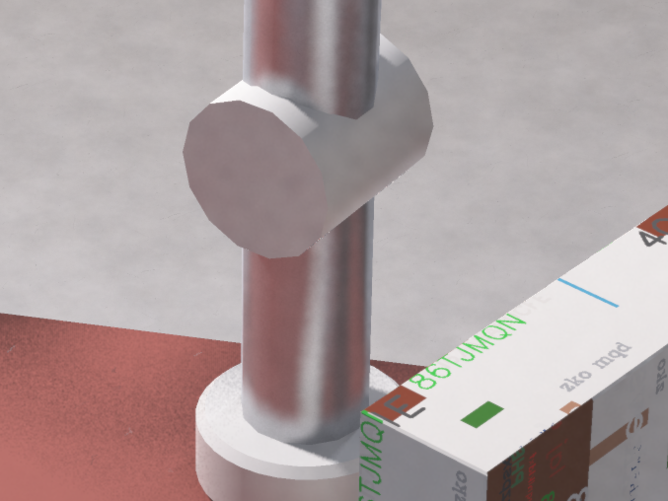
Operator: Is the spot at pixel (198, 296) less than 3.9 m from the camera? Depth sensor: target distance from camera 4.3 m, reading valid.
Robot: no
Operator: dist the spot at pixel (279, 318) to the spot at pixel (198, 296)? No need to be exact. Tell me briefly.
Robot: Straight line: 2.3 m.
